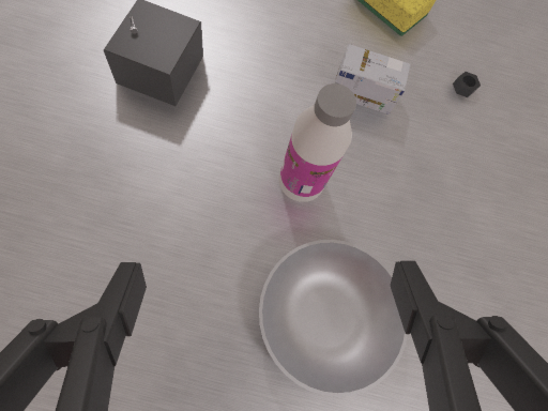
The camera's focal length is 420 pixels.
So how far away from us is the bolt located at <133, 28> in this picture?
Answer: 16.5 inches
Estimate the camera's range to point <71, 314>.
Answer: 14.8 inches
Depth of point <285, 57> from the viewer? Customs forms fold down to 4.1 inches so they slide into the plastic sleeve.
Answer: 19.9 inches
